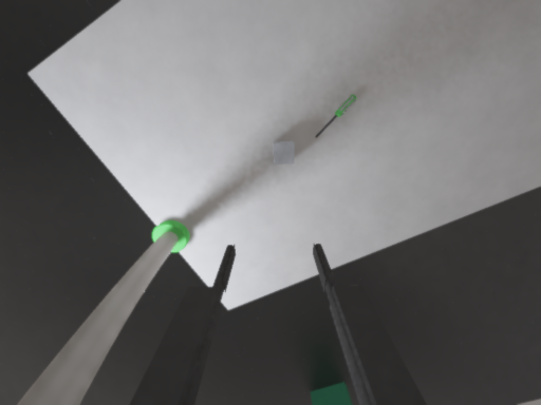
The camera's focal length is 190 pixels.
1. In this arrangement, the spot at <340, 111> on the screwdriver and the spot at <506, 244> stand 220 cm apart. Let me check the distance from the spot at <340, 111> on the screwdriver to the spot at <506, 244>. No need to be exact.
220 cm.
